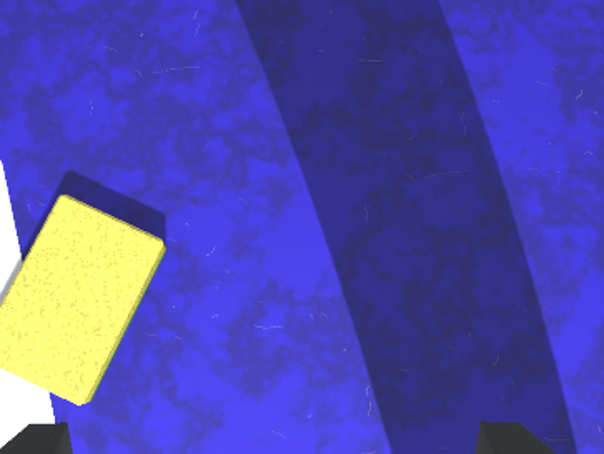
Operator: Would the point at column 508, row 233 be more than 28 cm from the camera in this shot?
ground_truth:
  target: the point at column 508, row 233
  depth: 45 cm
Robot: Yes.
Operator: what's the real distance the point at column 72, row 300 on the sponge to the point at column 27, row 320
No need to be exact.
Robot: 3 cm.
